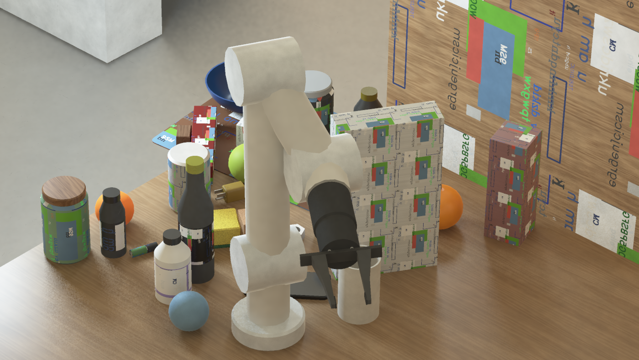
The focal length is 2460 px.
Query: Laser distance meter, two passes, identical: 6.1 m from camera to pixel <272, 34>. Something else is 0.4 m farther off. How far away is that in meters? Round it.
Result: 6.5 m.
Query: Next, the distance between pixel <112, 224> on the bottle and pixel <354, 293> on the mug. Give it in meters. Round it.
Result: ~0.4 m.
